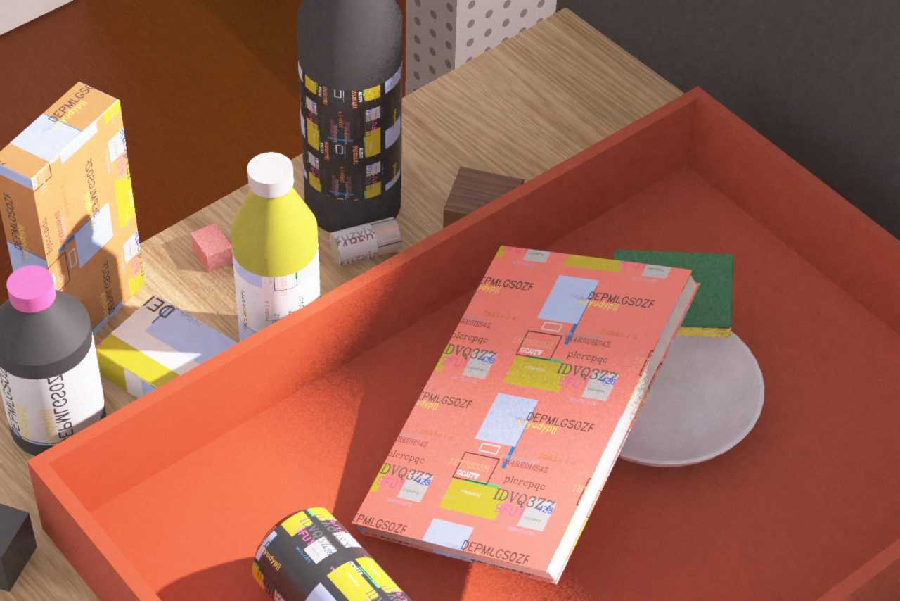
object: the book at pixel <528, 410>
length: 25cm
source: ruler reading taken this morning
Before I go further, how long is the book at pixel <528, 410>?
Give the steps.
Physical size ≈ 25.0 cm (your figure)
Answer: 25.0 cm
